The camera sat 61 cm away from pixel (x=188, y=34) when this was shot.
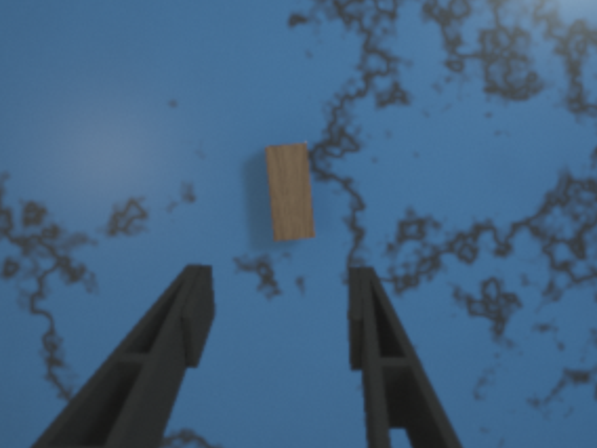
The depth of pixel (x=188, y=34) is 61 cm.
